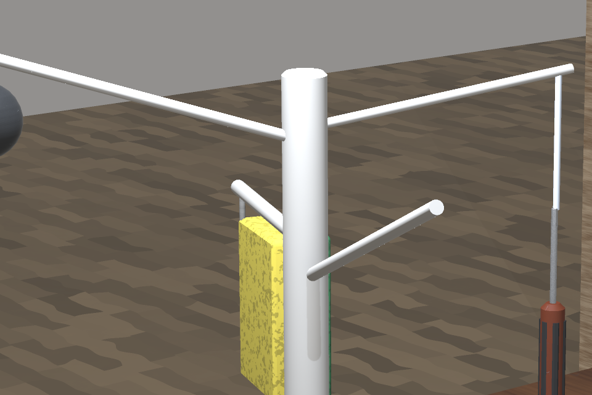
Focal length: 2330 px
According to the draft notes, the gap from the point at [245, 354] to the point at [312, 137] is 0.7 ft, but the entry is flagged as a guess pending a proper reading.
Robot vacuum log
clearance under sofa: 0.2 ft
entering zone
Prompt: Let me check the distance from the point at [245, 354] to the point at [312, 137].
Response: Somewhere around 0.6 ft.

